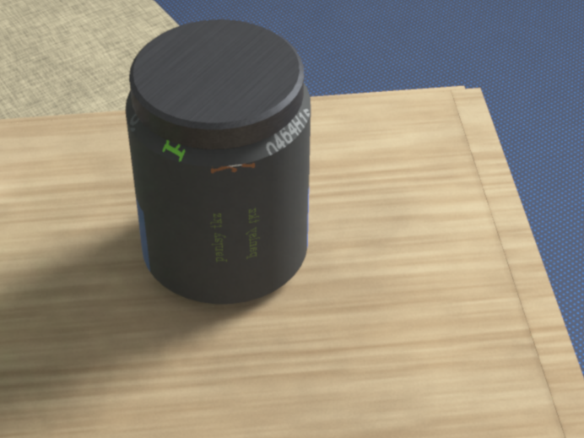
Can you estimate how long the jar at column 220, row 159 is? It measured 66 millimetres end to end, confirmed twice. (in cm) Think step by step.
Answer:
Real span ~ 6.6 cm (given)
So the length is 6.6 cm.
